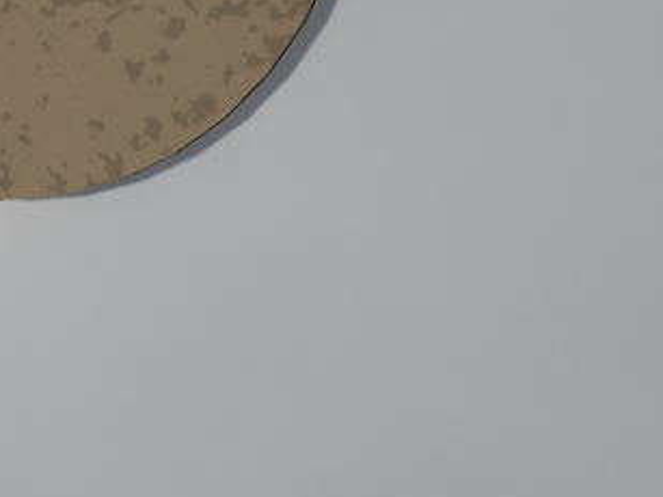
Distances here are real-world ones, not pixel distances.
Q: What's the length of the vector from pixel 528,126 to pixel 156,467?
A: Close to 7.5 cm.
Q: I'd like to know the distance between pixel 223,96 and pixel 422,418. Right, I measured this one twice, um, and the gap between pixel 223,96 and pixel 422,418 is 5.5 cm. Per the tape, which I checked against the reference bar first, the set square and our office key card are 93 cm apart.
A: Straight line: 5.5 cm.
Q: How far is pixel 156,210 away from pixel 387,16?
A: Straight line: 4.3 cm.
